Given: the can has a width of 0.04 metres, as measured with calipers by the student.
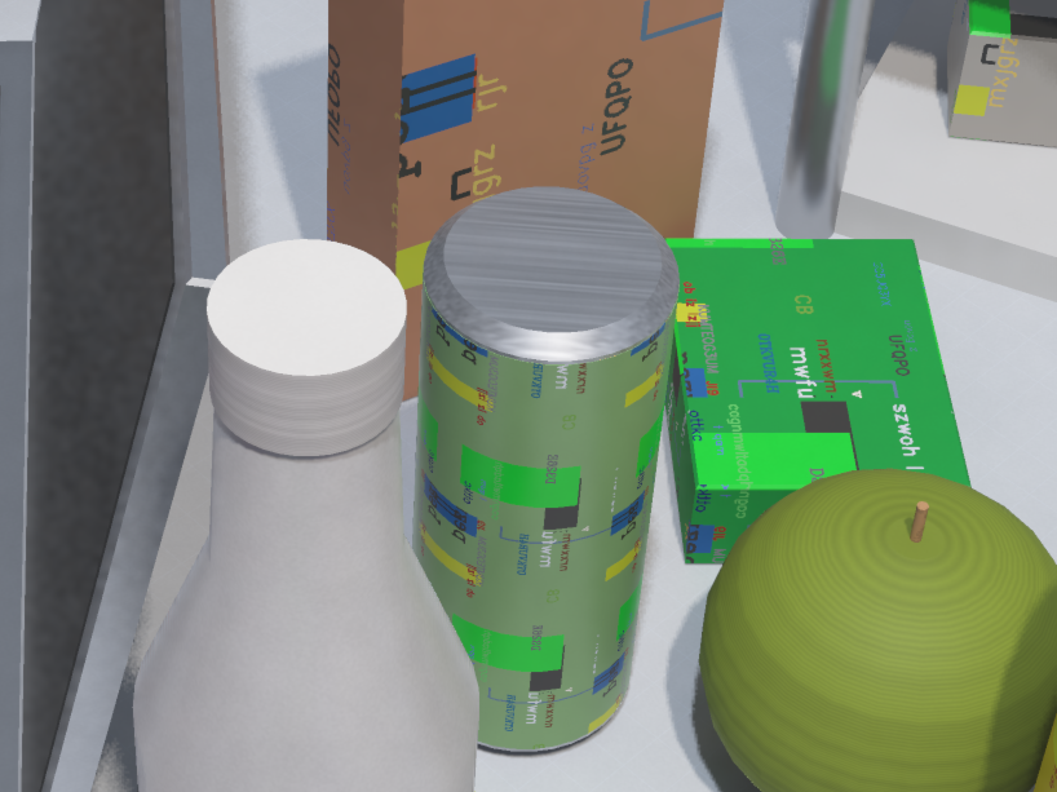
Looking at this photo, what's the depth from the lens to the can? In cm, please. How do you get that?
Real size = 4.0 cm (as stated)
Edge pixels: (414, 464), (656, 474)
Size in the image = sqrt((656 - 414)^2 + (474 - 464)^2) = 242 px
Focal length: about 2760 px
Depth = focal length * real size / size in the image = 2760 * 4.0 / 242 = 45.6 cm
